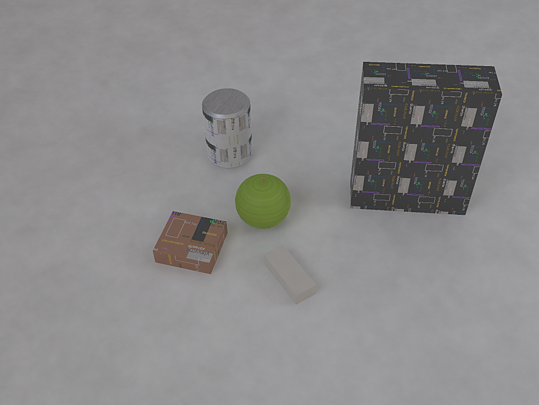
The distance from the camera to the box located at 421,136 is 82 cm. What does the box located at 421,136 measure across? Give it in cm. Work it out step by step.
Depth ≈ 82.0 cm, as given
Edges: (355, 133), (487, 141)
Span in pixels = √((487 - 355)² + (141 - 133)²) = 132 px
Focal length ≈ 620 px
Real span = depth · span in pixels / focal length = 82.0 · 132 / 620 = 17.5 cm
